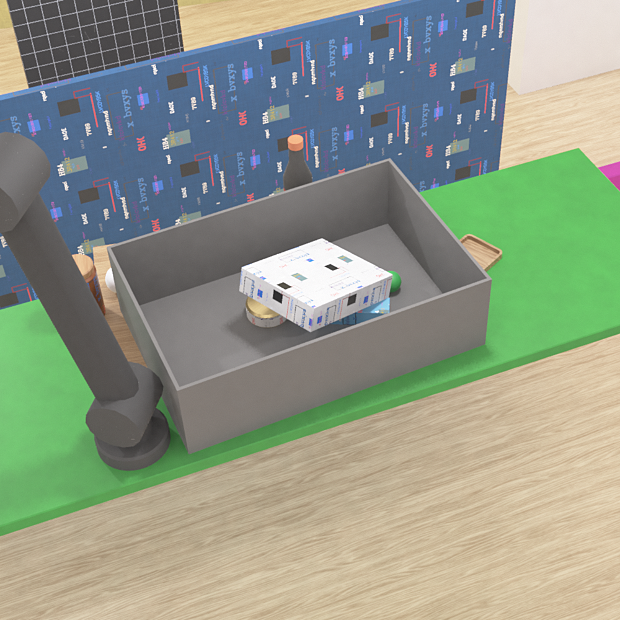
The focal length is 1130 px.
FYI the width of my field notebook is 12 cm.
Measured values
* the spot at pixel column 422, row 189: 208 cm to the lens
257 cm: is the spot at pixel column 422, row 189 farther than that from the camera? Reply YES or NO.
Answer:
NO
